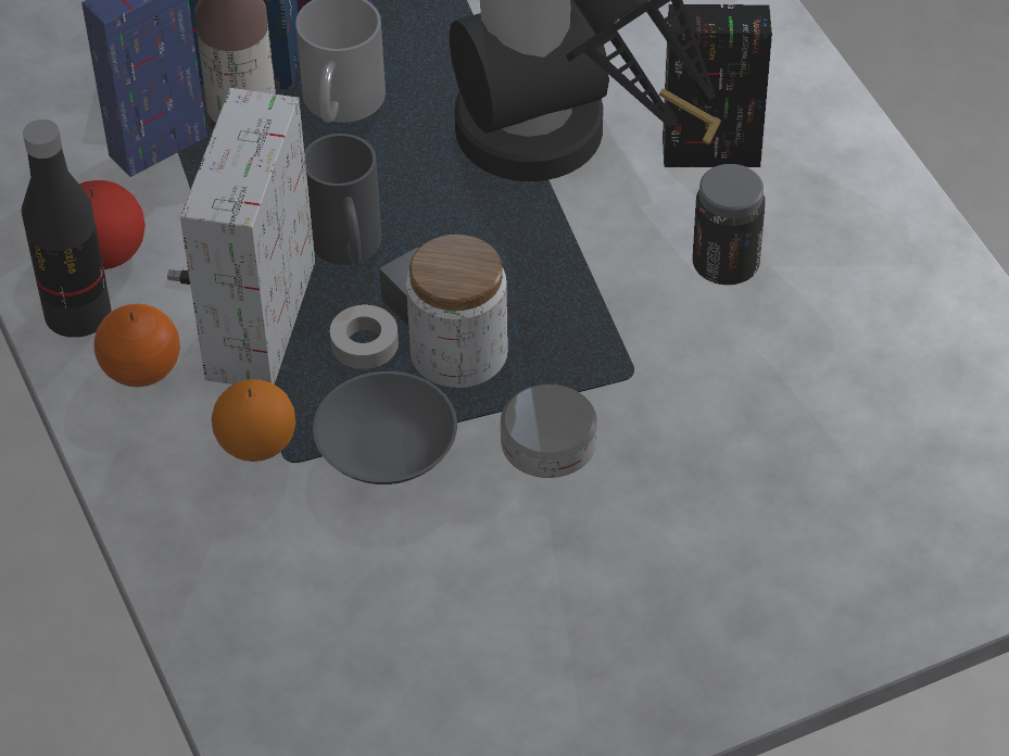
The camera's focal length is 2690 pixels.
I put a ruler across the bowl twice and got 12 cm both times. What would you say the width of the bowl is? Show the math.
Physical size ≈ 12.0 cm (from the question)
No estimate is needed, so the answer is 12.0 cm.
